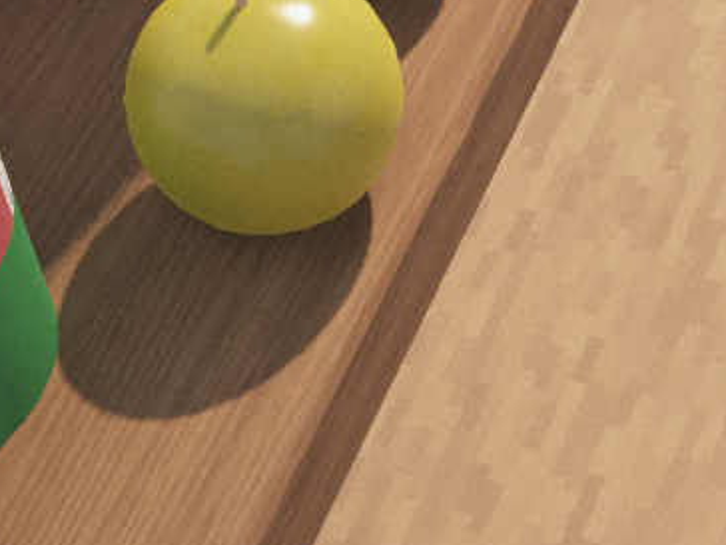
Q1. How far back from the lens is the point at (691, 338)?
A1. 136 cm

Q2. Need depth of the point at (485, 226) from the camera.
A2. 143.9 cm

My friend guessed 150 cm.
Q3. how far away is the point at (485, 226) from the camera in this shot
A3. 143.9 cm

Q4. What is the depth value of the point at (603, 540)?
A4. 127.8 cm

